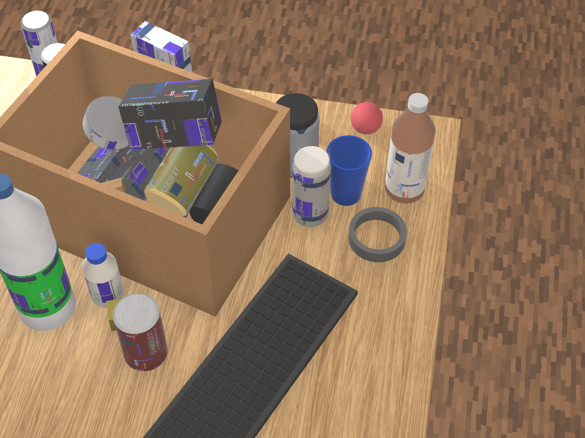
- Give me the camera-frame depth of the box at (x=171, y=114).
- 1.44 meters
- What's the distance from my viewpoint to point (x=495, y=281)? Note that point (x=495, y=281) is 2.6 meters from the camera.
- 2.6 meters
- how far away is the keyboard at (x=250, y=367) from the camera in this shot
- 1.41 meters
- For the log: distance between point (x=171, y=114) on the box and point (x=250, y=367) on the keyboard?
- 0.38 meters
